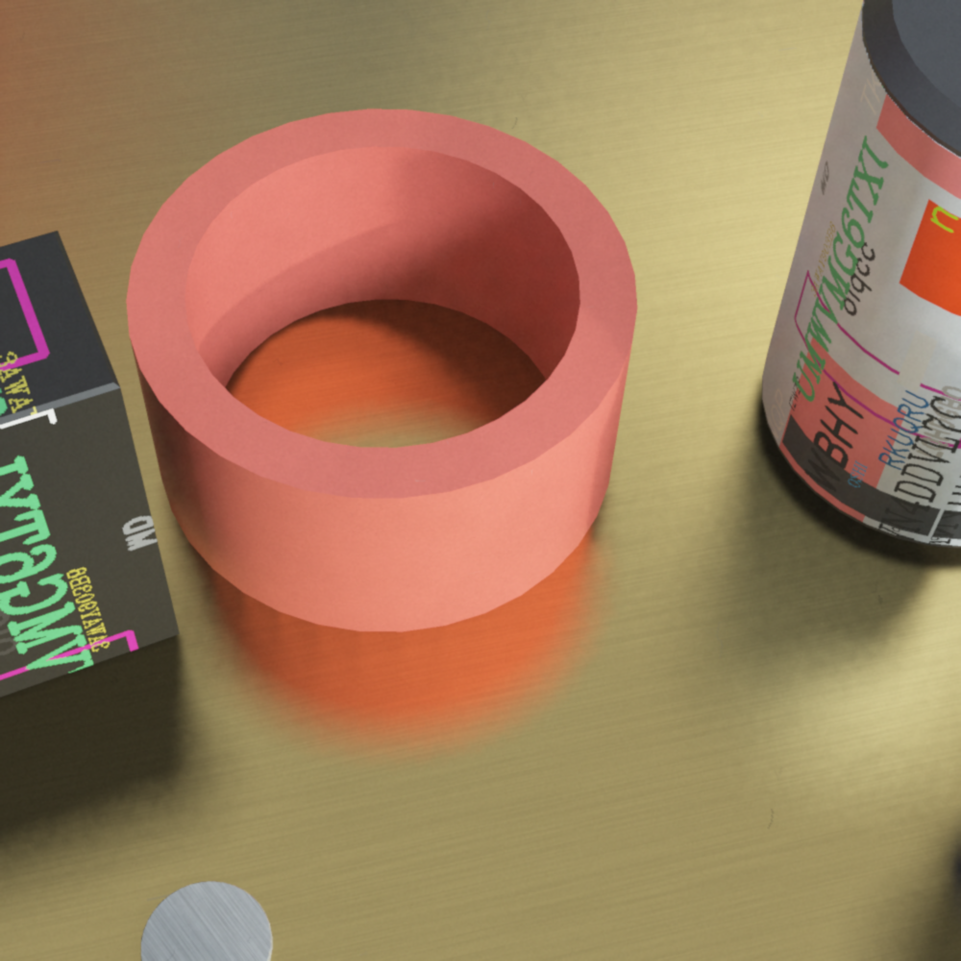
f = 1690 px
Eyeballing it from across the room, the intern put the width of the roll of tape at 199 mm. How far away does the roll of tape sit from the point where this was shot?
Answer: ~369 mm
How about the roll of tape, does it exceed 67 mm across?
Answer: yes
